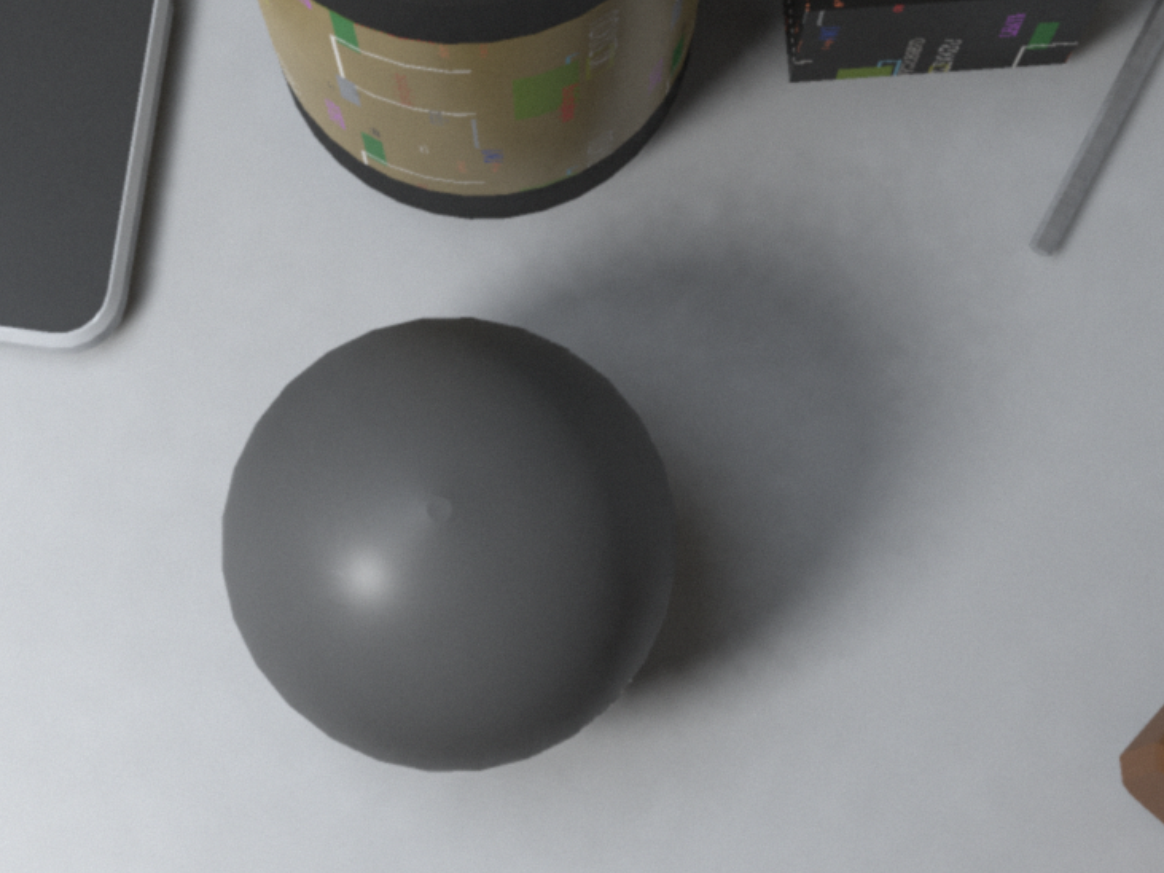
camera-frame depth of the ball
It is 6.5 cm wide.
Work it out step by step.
Actual size ≈ 6.5 cm (given)
Opposite edges: (222, 544), (675, 544)
Size in pixels = 675 - 222 = 453 px
Focal length ≈ 2800 px
Depth = focal length · actual size / size in pixels = 2800 · 6.5 / 453 = 40.2 cm
